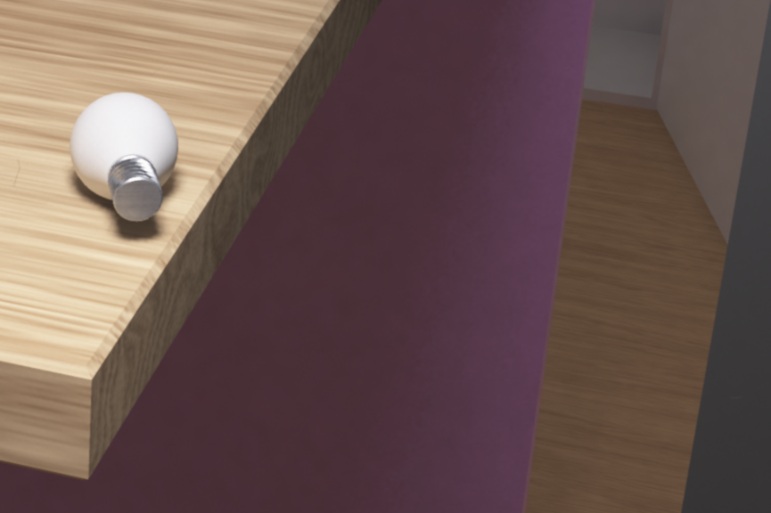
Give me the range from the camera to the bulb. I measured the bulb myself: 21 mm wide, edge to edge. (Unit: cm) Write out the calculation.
Physical size ≈ 2.1 cm (as stated)
Edge pixels: (71, 135), (172, 171)
Apparent size = √((172 - 71)² + (171 - 135)²) = 107 px
Focal length ≈ 2420 px
Distance from the camera = focal length × physical size / apparent size = 2420 × 2.1 / 107 = 47.5 cm
